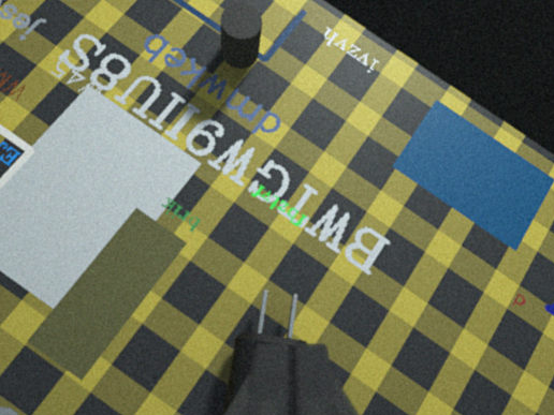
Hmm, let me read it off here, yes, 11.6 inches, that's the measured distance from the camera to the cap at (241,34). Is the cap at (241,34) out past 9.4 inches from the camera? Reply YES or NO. YES
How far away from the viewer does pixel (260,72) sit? Roughly 12.8 inches
